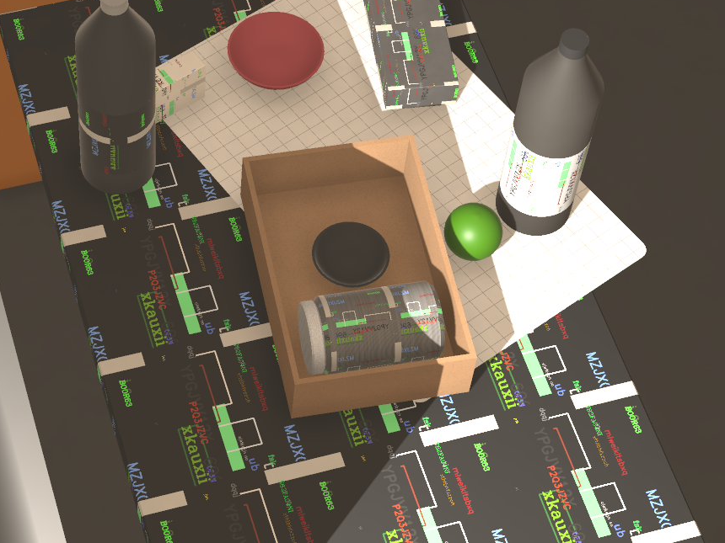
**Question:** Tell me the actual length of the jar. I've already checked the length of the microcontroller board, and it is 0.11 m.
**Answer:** ~0.16 m

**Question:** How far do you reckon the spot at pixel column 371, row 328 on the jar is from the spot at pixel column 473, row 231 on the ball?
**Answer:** ~0.19 m

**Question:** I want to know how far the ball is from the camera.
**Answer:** ~2.44 m

